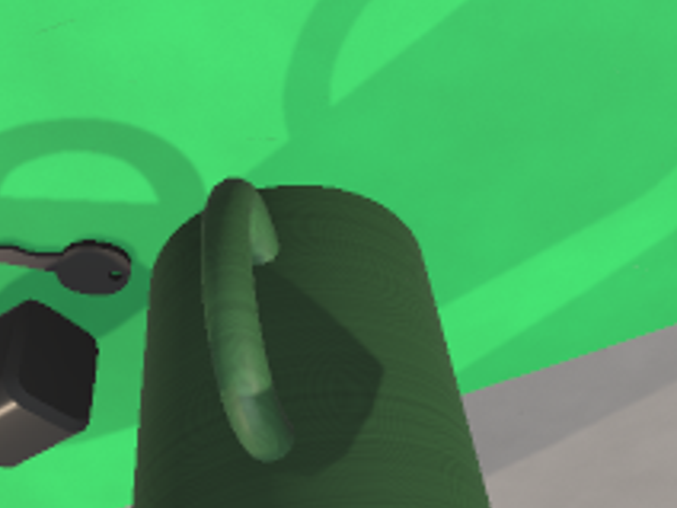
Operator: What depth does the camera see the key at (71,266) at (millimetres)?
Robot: 233 mm.
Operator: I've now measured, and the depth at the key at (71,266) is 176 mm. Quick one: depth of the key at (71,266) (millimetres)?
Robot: 176 mm.
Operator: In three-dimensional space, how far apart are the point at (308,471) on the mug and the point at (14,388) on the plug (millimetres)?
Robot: 75 mm.
